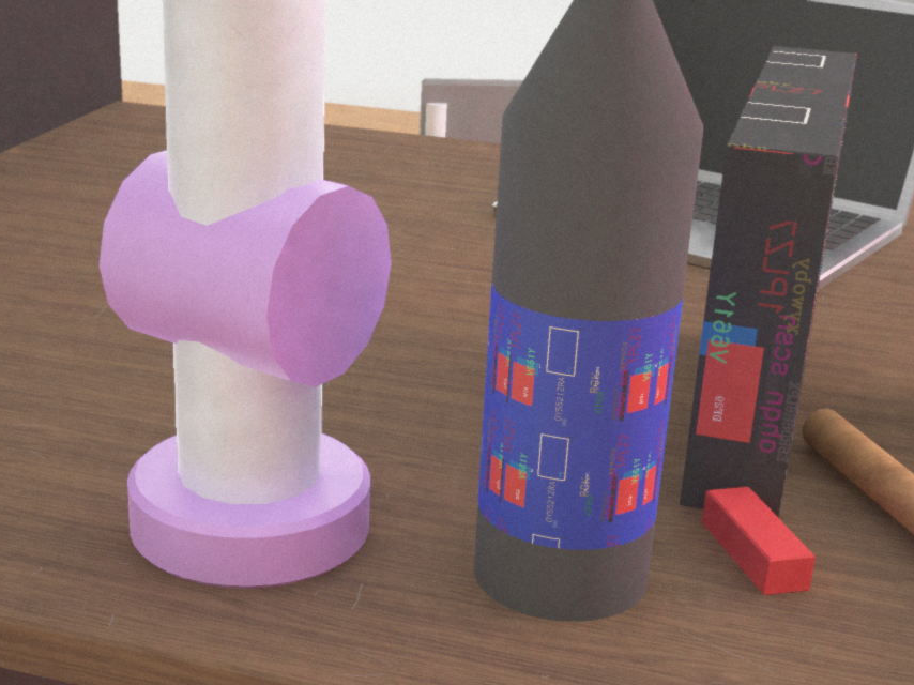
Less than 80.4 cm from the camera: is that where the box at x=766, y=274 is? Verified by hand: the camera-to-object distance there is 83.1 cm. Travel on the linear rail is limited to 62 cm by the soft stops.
No

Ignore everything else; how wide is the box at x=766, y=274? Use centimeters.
Around 6 cm

